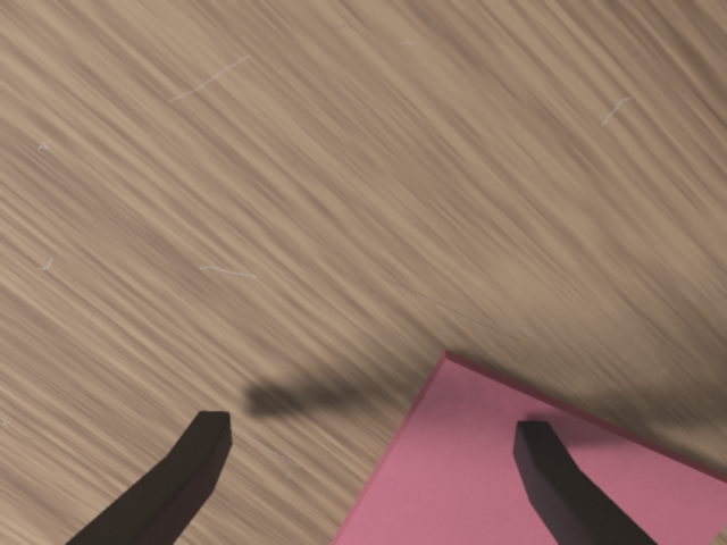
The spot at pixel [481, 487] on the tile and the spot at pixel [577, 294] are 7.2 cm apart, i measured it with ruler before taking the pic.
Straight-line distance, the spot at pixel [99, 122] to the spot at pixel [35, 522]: 15.8 cm.
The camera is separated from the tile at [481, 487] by 17.8 cm.
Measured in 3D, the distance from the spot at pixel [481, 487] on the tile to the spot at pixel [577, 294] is 7.2 cm.
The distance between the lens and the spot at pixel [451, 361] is 16.2 cm.
